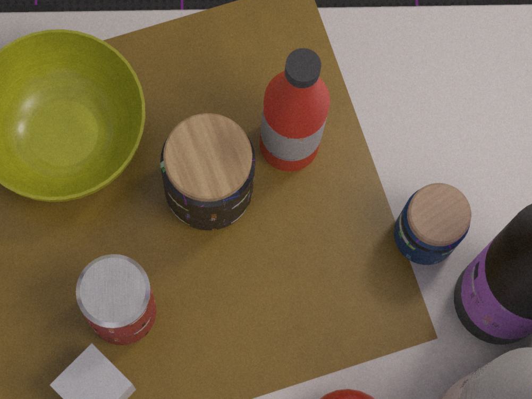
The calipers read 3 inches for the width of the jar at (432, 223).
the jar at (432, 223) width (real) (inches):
3
